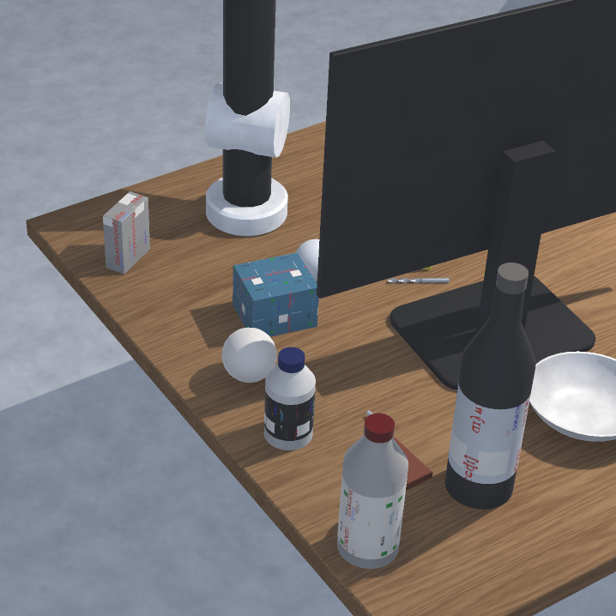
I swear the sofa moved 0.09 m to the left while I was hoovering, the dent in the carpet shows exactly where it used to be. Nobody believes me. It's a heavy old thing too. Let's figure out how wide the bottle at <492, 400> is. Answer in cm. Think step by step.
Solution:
Distance from the camera ≈ 149.5 cm
Edge pixels: (459, 379), (530, 391)
Span in the image = √((530 − 459)² + (391 − 379)²) = 72 px
Focal length ≈ 1440 px
Real span = distance from the camera × span in the image / focal length = 149.5 × 72 / 1440 = 7.5 cm
